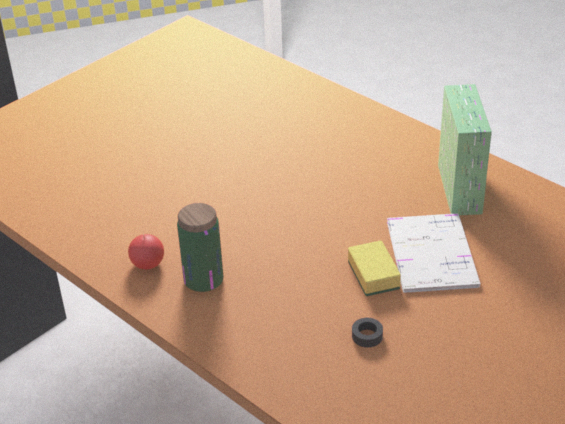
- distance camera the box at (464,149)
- 1.94 meters.
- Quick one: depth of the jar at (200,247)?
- 1.81 meters.
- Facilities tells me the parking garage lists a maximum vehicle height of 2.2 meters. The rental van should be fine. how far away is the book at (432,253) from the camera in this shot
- 1.93 meters.
